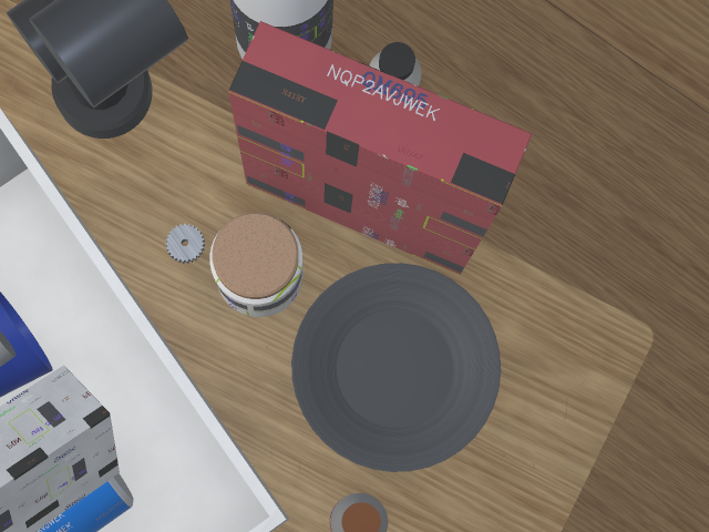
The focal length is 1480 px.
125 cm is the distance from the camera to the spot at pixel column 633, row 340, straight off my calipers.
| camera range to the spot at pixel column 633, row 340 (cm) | 125 |
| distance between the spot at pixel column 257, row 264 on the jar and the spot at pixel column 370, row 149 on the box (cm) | 21 |
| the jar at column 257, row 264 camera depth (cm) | 115 |
